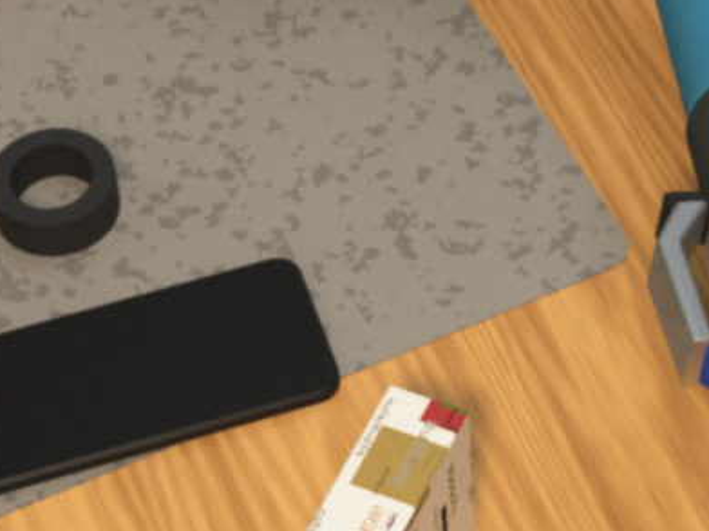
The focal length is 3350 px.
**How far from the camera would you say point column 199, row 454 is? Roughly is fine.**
123 centimeters

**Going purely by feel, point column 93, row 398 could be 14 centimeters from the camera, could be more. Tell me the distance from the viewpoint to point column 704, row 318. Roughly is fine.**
109 centimeters

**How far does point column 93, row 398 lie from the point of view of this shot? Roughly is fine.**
123 centimeters

